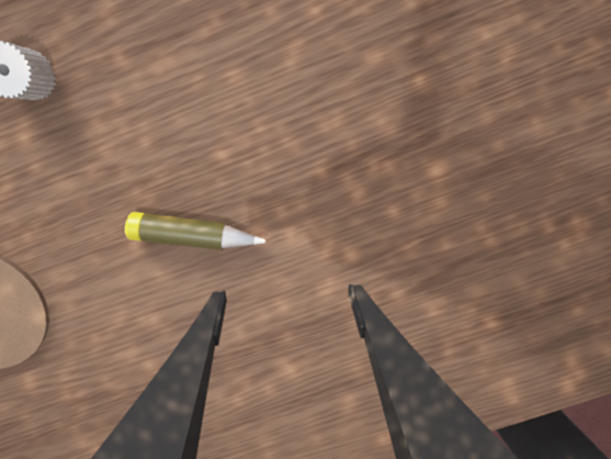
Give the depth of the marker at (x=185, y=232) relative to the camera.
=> 8.8 inches.
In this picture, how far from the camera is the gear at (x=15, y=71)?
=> 7.3 inches.
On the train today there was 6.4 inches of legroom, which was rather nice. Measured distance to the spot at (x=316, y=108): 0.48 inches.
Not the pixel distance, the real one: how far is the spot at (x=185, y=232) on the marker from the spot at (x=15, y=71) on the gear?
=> 4.8 inches.
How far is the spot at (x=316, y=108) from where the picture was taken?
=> It looks closer to 8.9 inches, so I'd double-check that 0.48 inches.
